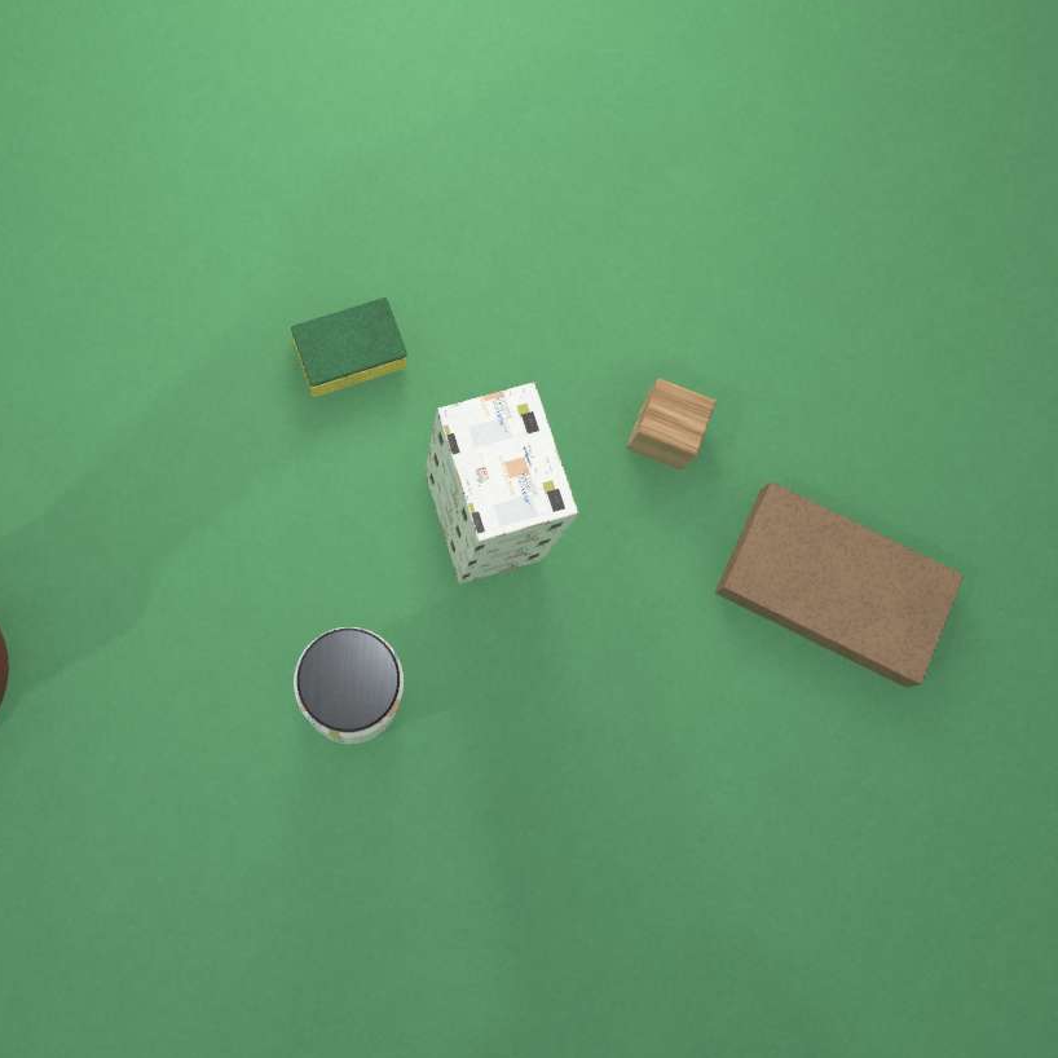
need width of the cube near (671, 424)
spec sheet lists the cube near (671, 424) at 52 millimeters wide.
52 millimeters

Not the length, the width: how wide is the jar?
74 millimeters

